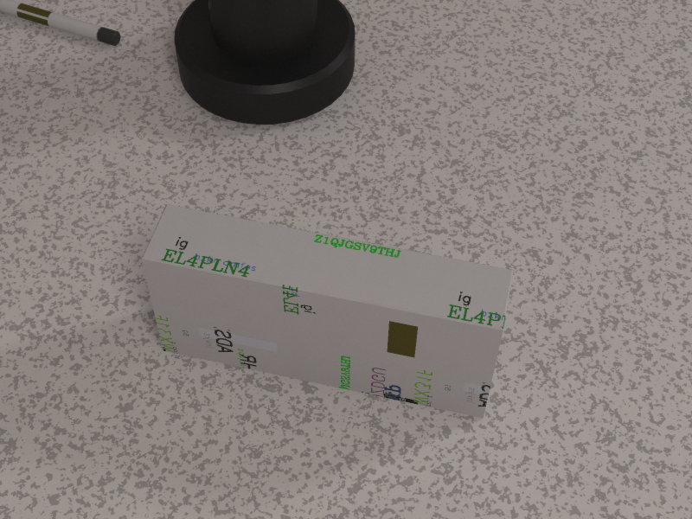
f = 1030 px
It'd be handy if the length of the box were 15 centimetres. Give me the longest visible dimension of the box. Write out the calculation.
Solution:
Distance from the camera ≈ 50.9 cm
Opposite edges: (143, 269), (499, 344)
Size in pixels = √((499 − 143)² + (344 − 269)²) = 364 px
Physical size = distance from the camera × size in pixels / focal length = 50.9 × 364 / 1030 = 18.0 cm
